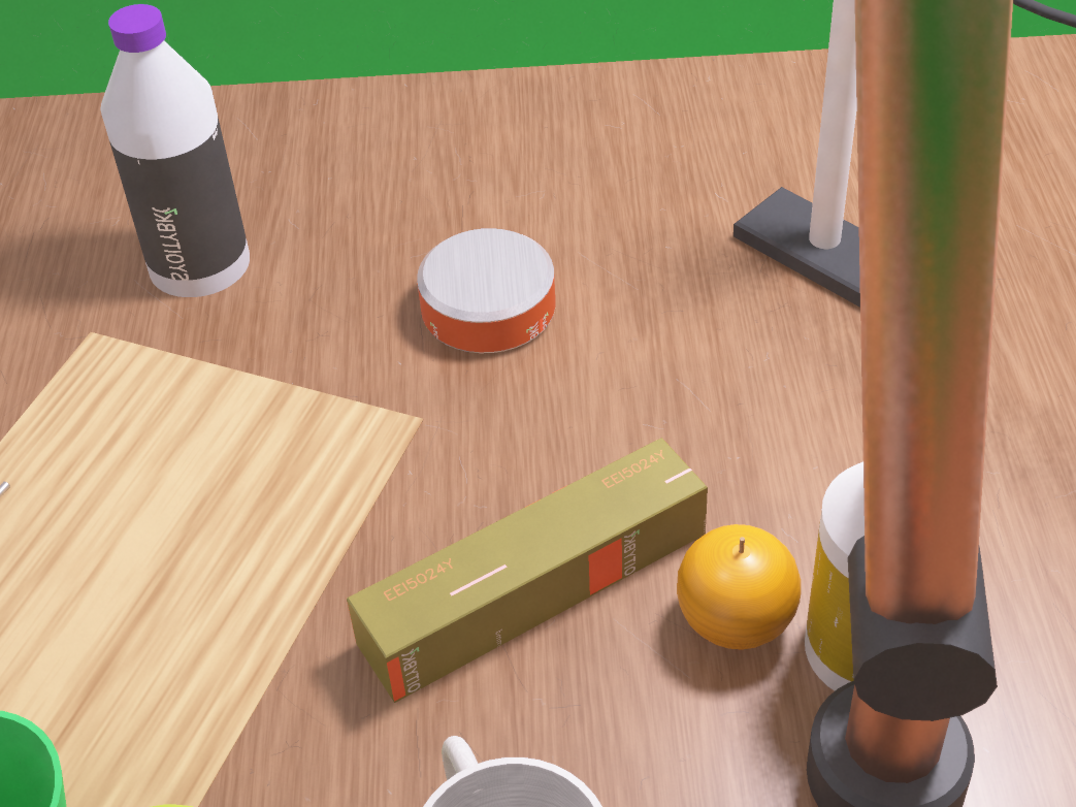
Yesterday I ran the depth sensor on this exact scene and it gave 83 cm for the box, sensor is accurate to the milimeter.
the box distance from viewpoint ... 83 cm
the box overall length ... 20.5 cm
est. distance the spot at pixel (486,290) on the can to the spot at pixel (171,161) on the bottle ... 21.1 cm
